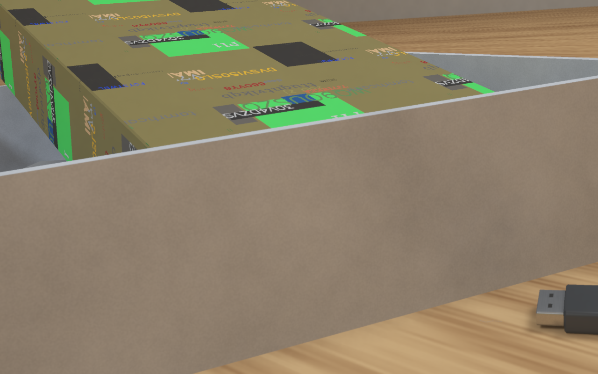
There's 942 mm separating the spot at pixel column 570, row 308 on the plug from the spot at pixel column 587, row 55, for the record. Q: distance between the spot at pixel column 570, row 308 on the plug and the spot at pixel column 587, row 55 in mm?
942
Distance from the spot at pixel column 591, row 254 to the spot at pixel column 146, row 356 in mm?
180
